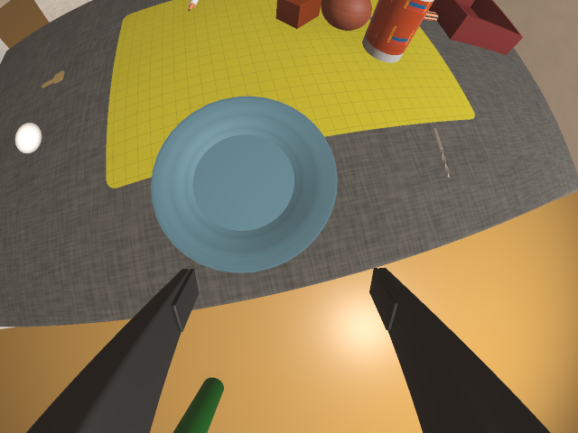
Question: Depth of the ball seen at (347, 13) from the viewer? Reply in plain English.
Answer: It's 0.251 metres away.

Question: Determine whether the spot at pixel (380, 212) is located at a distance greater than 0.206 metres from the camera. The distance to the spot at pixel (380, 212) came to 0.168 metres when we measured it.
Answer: No.

